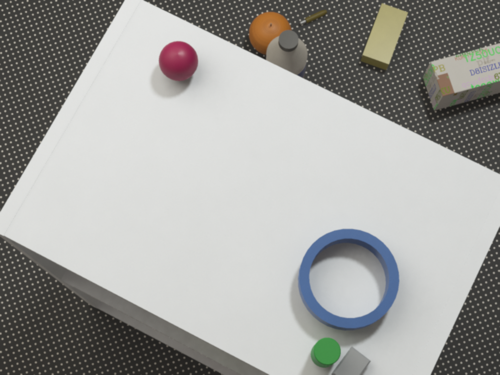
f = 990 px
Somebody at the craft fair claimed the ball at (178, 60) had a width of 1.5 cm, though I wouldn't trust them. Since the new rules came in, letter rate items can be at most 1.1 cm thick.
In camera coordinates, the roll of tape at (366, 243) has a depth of 95.1 cm.
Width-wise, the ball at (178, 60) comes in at 3.9 cm.
